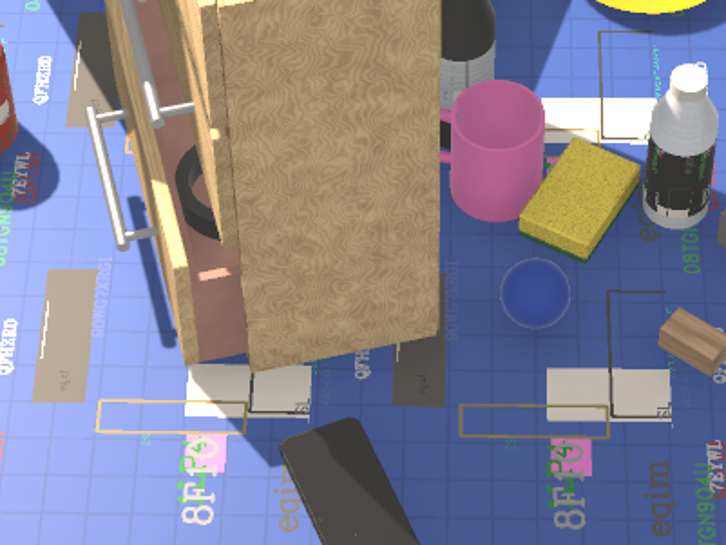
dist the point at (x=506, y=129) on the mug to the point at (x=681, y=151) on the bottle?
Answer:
Looks like 0.18 m.
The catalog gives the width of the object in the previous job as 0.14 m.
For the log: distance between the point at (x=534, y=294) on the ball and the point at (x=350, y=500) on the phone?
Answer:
It comes to 0.23 m.
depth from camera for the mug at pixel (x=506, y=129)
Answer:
It's roughly 2.34 m from the lens.
